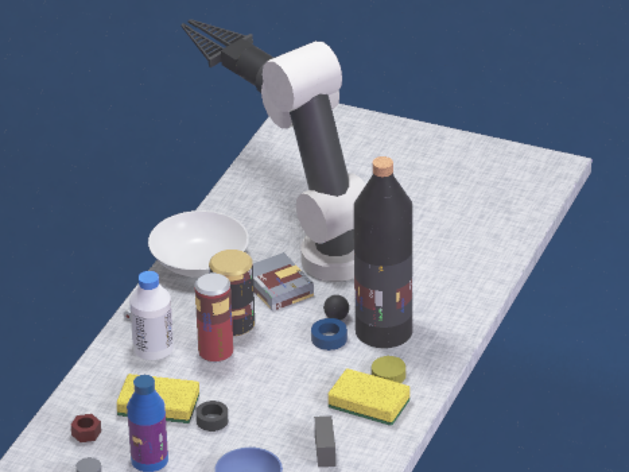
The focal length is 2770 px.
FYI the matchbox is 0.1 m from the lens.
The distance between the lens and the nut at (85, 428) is 4 m.
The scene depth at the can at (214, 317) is 4.1 m.
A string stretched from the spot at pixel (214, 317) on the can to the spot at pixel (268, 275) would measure 0.2 m.
